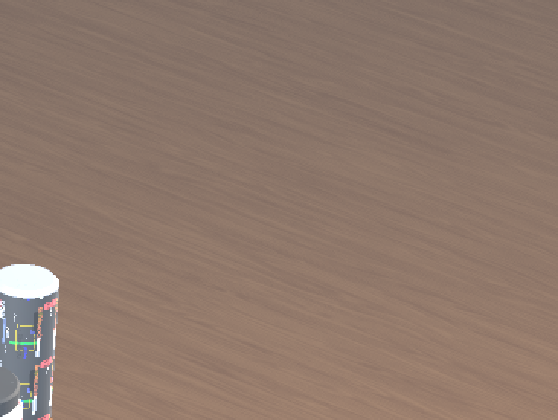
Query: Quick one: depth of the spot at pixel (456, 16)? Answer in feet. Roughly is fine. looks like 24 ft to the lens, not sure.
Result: ~22 ft.
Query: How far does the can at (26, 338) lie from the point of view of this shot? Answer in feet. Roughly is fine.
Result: ~12 ft.
